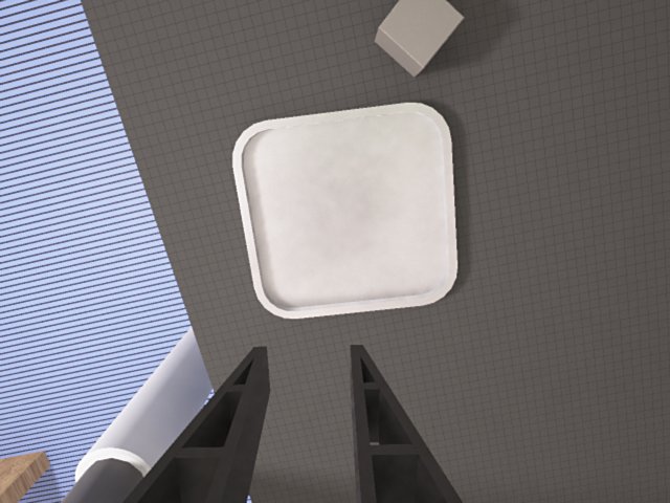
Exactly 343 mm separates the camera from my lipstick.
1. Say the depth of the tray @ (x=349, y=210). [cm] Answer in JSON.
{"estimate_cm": 39.6}
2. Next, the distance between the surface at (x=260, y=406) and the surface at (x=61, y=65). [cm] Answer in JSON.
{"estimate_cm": 114.8}
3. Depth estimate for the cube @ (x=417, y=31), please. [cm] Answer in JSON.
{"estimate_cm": 31.8}
